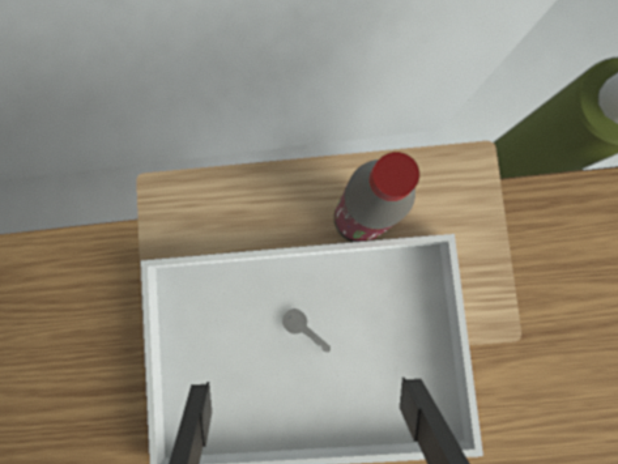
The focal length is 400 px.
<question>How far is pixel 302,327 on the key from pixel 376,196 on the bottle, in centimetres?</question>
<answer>Estimated: 16.9 cm.</answer>
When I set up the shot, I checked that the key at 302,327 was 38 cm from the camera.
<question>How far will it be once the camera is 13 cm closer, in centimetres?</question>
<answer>Going by the figure you gave, it's 25 cm.</answer>
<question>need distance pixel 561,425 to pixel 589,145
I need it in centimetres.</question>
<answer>It comes to 26.5 cm.</answer>
